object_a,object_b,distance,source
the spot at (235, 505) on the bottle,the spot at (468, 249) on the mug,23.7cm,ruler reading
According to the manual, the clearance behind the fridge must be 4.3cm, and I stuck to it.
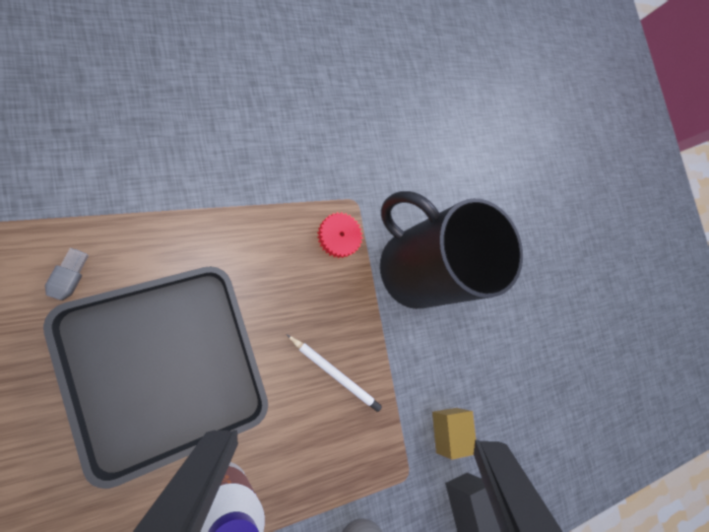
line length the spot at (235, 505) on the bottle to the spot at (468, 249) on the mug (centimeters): 23.7
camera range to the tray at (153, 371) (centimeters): 26.7
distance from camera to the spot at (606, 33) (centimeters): 52
